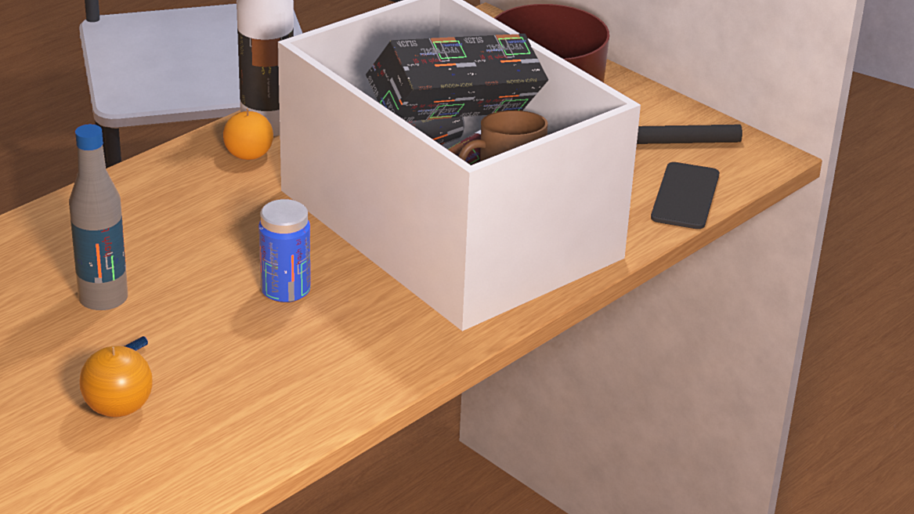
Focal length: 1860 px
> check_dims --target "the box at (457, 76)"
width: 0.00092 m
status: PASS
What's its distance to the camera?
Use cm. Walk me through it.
0.00092 m can't be right, so I'll go by the picture.
True span ≈ 9.7 cm
Endpoints: (454, 37), (459, 117)
Span in the image = √((459 − 454)² + (117 − 37)²) = 80 px
Depth = focal length × true span / span in the image = 1860 × 9.7 / 80 = 225.5 cm
